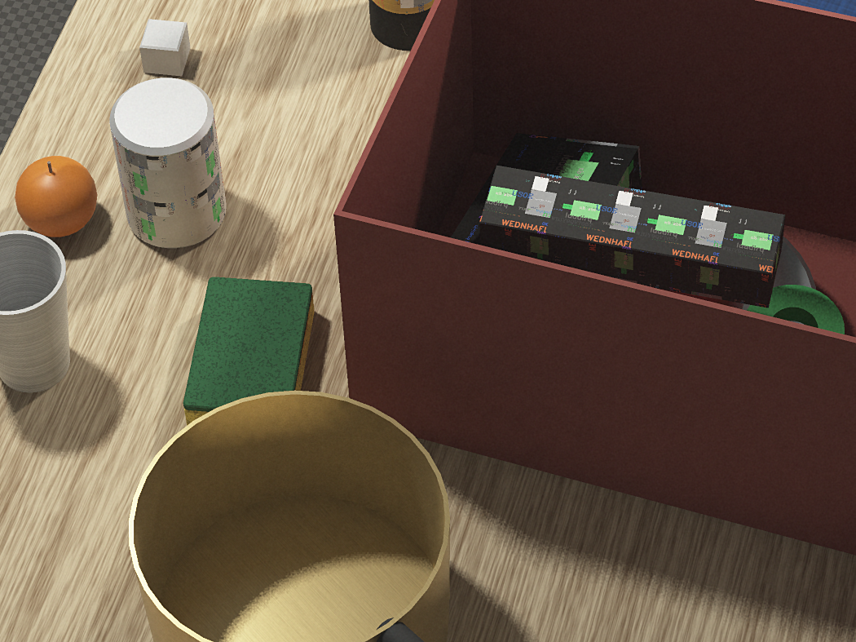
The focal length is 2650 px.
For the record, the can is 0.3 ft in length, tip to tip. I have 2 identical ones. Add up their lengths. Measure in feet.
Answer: 0.6 ft
